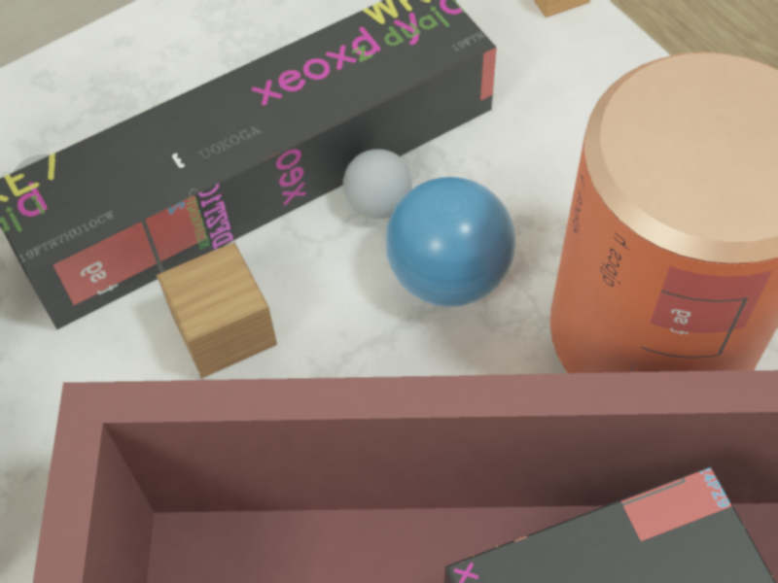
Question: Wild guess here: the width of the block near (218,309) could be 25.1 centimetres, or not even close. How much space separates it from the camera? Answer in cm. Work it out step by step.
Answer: Actual size: about 3.1 cm
Edge pixels: (177, 327), (260, 290)
Size in the image = sqrt((260 - 177)^2 + (327 - 290)^2) = 91 px
Focal length: about 1160 px
Distance = focal length * actual size / size in the image = 1160 * 3.1 / 91 = 39.5 cm
